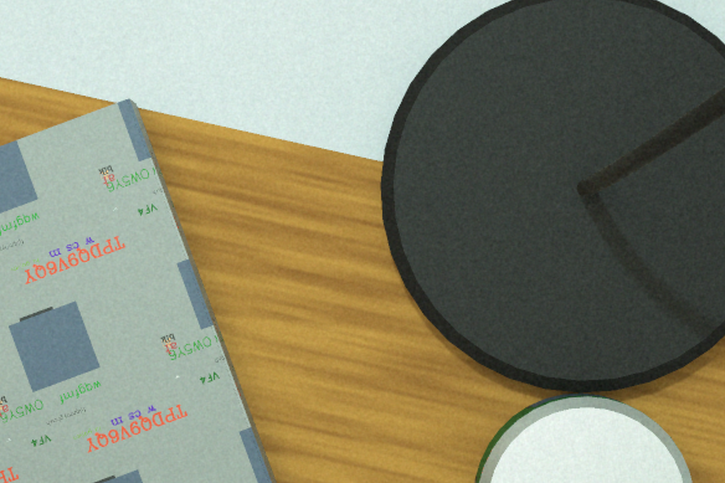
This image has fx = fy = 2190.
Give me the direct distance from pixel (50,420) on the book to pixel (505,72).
22.6 cm.
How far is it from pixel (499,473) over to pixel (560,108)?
14.6 cm.
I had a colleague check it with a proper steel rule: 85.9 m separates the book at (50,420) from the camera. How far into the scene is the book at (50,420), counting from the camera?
85.9 m can't be right. It looks like about 85.9 cm.
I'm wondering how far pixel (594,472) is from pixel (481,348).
6.6 cm.
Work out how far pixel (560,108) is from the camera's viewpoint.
87 cm.
